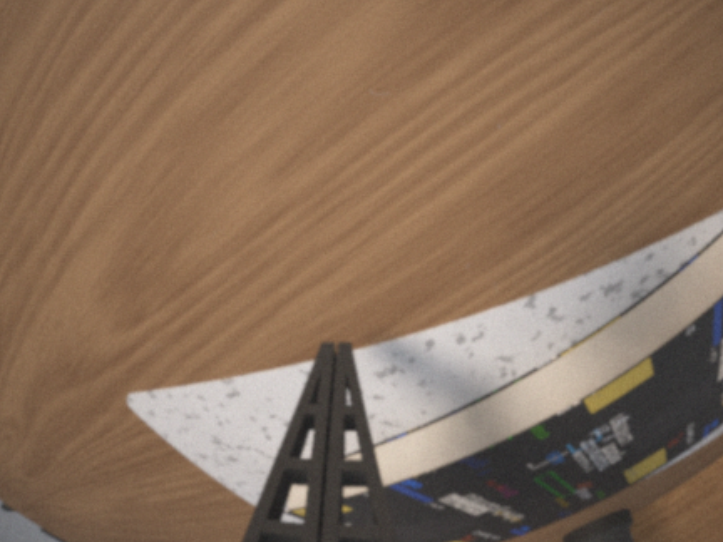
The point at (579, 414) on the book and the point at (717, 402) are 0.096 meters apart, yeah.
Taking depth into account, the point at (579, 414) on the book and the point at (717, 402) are 0.096 meters apart.
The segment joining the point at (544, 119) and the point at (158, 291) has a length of 0.105 meters.
